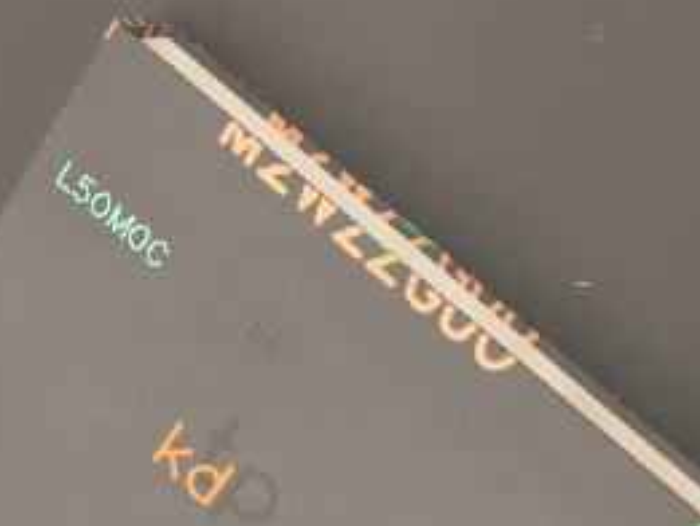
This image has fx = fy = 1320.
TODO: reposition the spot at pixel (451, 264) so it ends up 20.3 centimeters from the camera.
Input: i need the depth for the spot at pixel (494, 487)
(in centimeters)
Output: About 19.1 centimeters.
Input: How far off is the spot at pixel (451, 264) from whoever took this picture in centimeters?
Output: Approximately 20.2 centimeters.
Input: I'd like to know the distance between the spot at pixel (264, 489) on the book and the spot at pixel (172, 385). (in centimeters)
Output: About 2.2 centimeters apart.
